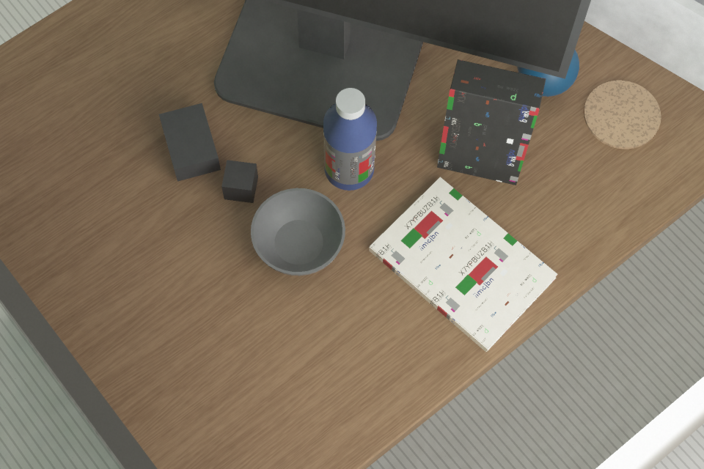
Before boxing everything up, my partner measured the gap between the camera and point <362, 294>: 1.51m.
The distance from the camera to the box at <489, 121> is 1.44m.
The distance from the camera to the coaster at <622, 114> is 1.61m.
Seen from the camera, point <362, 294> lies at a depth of 1.51m.
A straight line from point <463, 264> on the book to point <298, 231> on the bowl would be 0.21m long.
